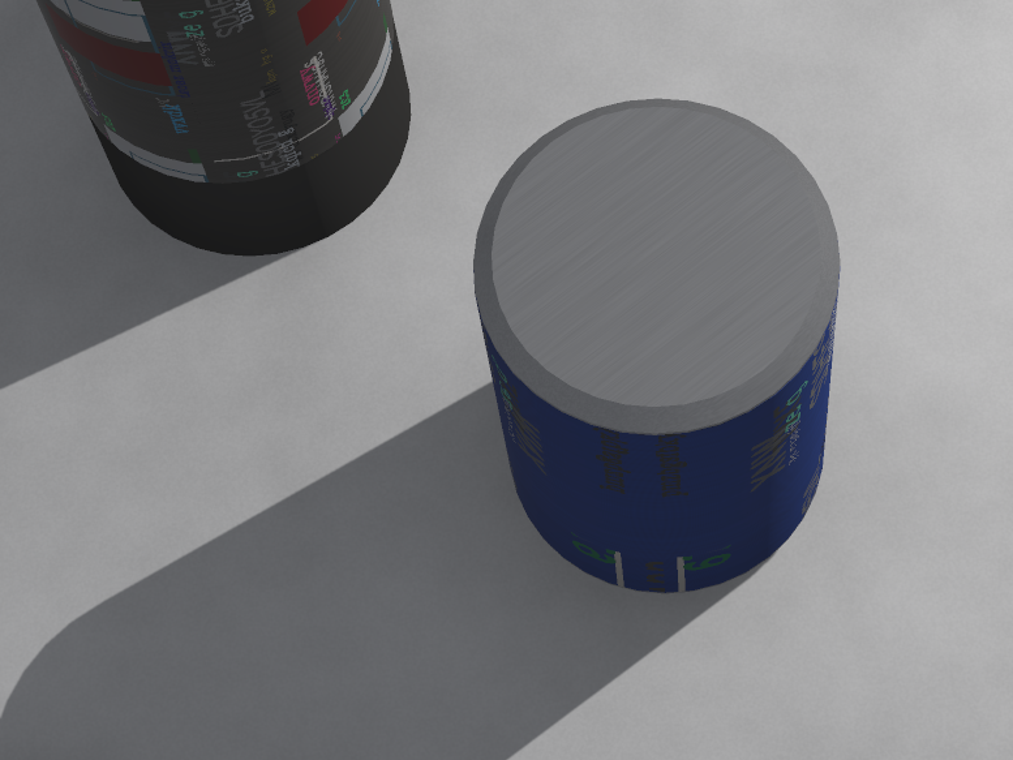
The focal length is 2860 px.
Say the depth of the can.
Around 567 millimetres
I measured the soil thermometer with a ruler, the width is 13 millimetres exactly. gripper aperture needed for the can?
Around 72 millimetres
